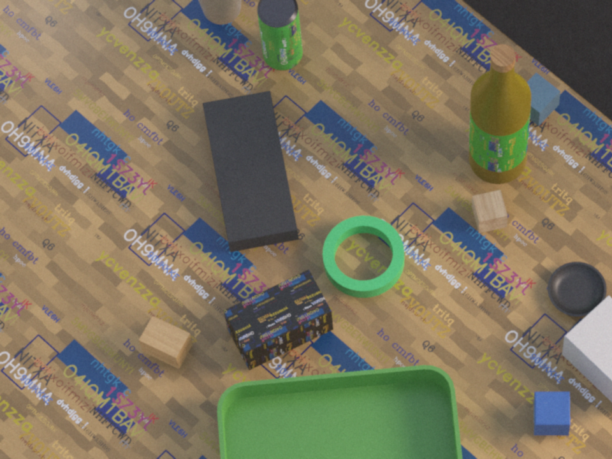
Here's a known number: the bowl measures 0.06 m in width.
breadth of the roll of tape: 0.09 m
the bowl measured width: 0.06 m
